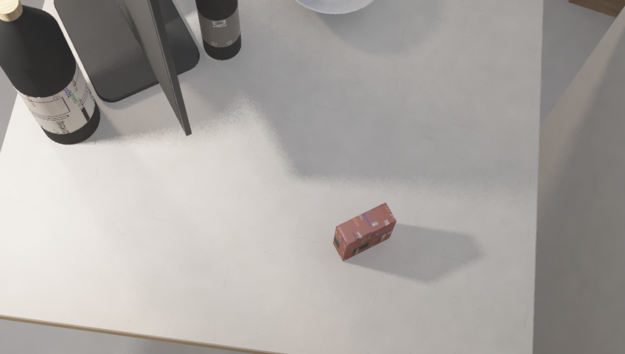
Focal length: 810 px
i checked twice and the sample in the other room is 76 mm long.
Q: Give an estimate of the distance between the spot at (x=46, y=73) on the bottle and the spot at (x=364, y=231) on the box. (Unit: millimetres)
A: About 458 mm.
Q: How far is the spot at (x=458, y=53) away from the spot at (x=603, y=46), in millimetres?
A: About 422 mm.
